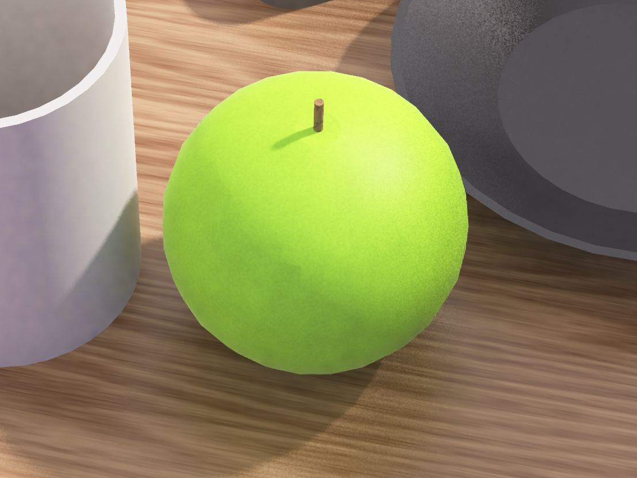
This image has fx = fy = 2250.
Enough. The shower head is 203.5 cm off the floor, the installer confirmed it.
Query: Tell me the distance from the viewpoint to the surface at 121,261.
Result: 62.3 cm.
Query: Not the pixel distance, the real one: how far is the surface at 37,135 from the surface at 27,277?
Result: 5.4 cm.
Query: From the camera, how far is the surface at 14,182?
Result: 56.6 cm.
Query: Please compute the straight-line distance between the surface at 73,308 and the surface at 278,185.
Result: 7.8 cm.
